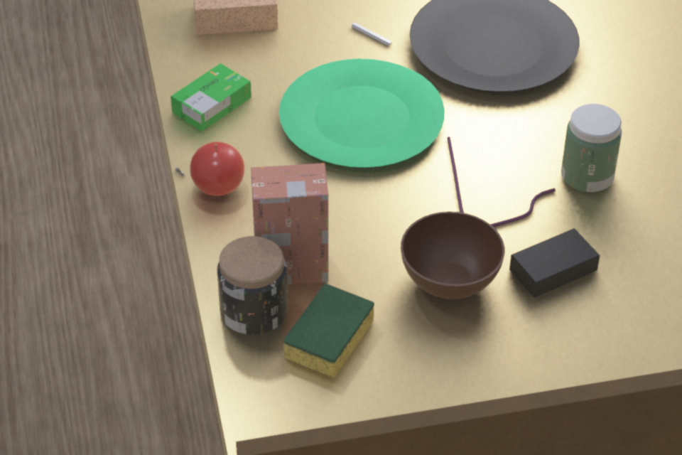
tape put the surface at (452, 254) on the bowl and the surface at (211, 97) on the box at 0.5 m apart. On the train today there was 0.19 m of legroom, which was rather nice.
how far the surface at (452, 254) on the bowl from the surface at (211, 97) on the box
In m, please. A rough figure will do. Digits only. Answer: 0.5
